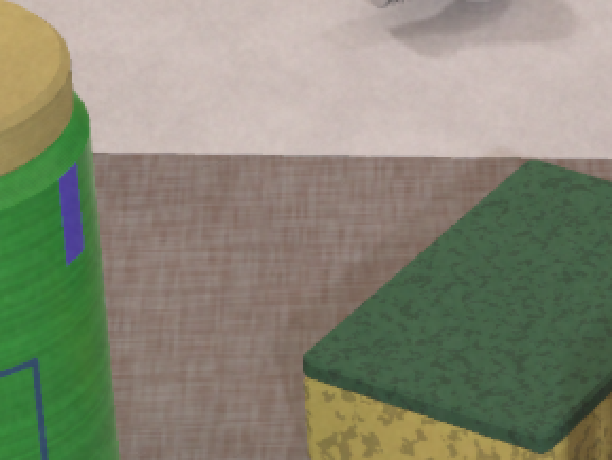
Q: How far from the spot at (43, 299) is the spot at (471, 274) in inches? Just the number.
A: 5.5
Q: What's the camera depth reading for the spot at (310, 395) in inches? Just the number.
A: 43.9
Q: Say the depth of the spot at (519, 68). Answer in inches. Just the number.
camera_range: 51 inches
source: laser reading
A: 51
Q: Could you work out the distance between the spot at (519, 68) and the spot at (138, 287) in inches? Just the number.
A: 6
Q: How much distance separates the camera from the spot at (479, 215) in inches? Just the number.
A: 45.9
